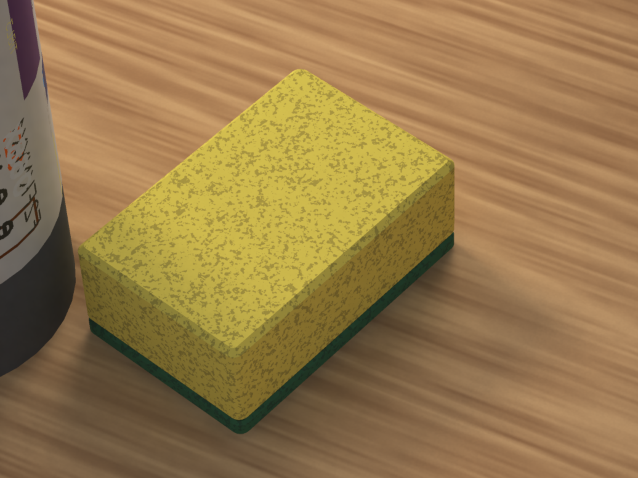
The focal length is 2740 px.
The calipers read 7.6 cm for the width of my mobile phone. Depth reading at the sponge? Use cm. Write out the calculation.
Actual size ~ 7.5 cm
Edges: (190, 155), (353, 336)
Size in the image = sqrt((353 - 190)**2 + (336 - 155)**2) = 244 px
Depth = focal length * actual size / size in the image = 2740 * 7.5 / 244 = 84.2 cm
